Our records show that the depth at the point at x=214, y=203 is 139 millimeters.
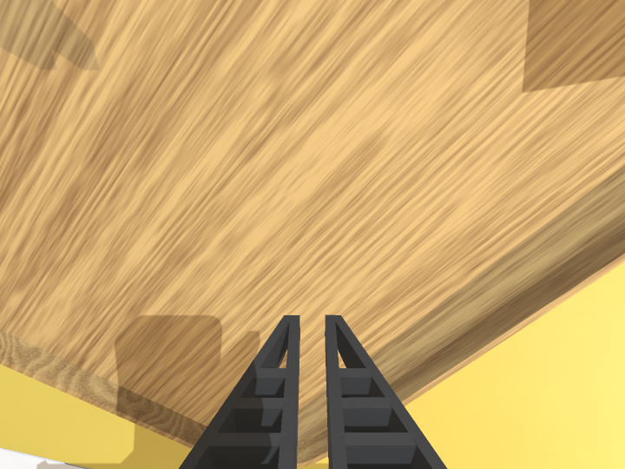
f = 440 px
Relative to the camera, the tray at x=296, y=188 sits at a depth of 136 millimeters.
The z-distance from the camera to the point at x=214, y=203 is 139 millimeters.
